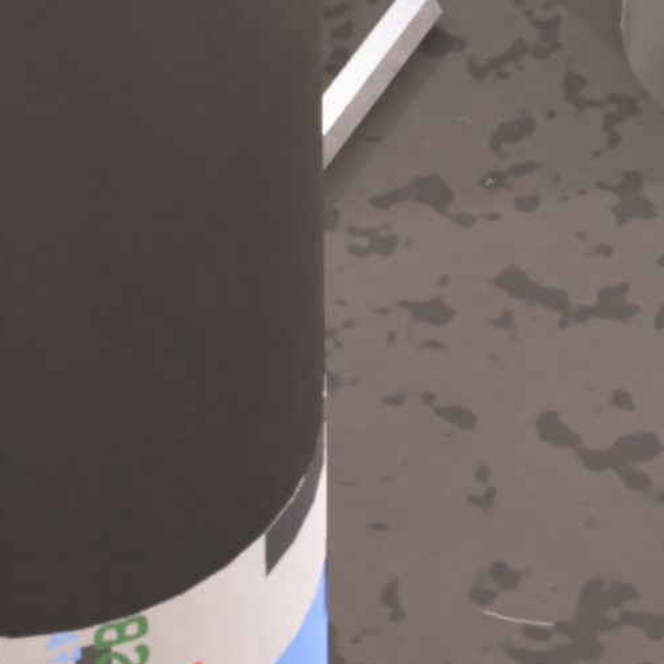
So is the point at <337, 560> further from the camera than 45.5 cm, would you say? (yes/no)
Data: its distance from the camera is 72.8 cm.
yes
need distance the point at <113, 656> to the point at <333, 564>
I get 17.5 cm.
